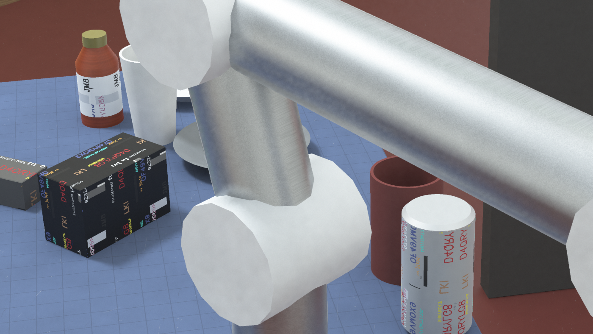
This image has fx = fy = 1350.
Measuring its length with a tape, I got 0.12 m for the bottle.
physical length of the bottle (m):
0.12
